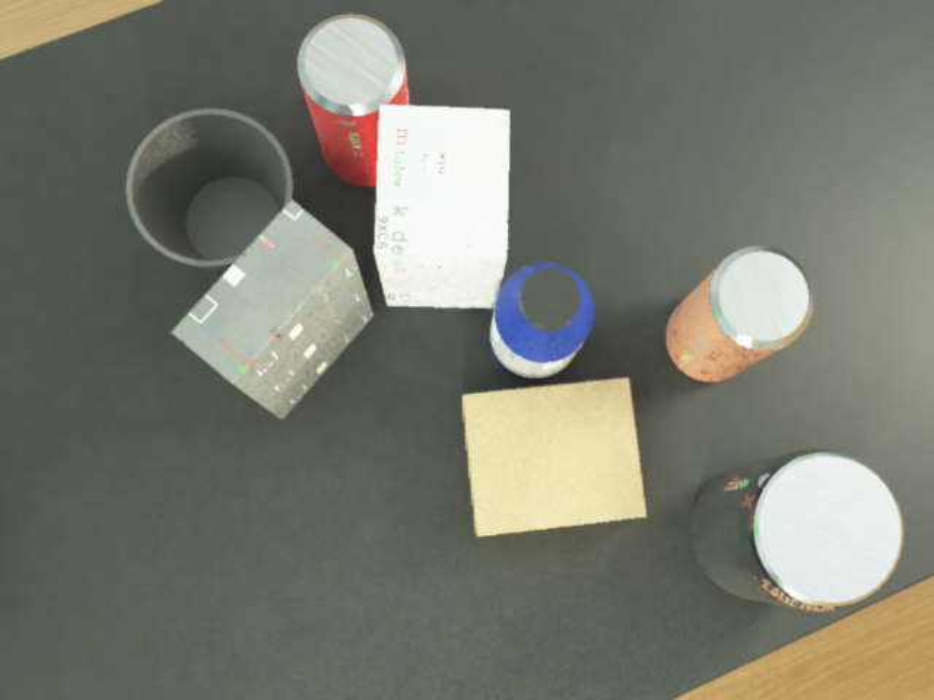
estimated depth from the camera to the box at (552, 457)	69.8 cm
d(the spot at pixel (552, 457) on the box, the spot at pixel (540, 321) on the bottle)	11.3 cm
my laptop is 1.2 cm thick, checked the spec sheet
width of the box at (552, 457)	9.5 cm
